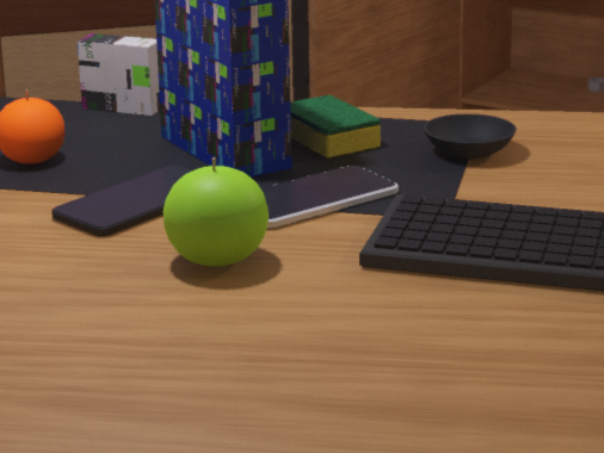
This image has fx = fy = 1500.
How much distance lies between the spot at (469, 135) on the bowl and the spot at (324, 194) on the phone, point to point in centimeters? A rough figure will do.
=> 21cm
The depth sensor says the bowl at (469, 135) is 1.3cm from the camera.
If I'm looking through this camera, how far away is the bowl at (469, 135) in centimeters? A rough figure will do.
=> Roughly 145cm. The 1.3cm figure must have the wrong number or unit.
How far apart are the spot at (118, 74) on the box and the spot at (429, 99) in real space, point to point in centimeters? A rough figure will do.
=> 122cm
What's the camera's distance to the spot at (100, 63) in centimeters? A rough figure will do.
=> 154cm
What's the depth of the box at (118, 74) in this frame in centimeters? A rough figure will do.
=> 154cm
